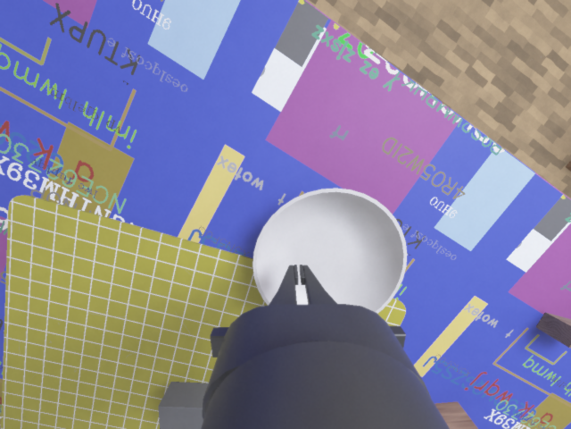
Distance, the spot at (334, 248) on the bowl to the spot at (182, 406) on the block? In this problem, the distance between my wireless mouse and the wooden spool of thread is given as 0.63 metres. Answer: 0.228 metres
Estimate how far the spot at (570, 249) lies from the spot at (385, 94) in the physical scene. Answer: 0.257 metres
